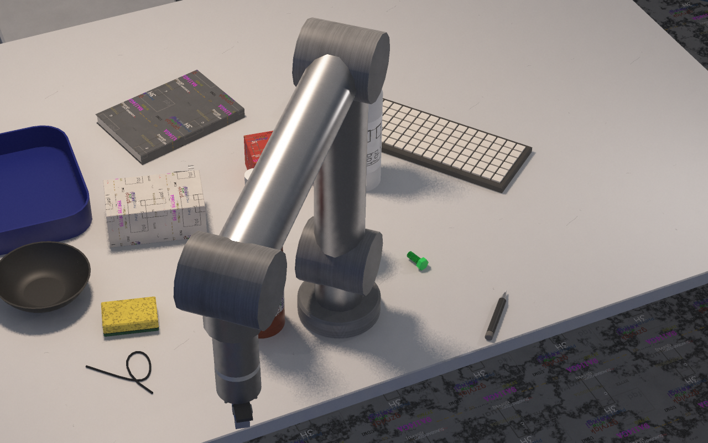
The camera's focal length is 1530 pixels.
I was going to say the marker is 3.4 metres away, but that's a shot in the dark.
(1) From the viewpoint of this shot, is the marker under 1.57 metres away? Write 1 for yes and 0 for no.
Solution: 0
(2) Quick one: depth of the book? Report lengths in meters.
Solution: ~2.78 metres.
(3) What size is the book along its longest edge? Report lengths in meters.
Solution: ~0.23 metres.
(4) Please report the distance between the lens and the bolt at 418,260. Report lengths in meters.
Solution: ~2.5 metres.
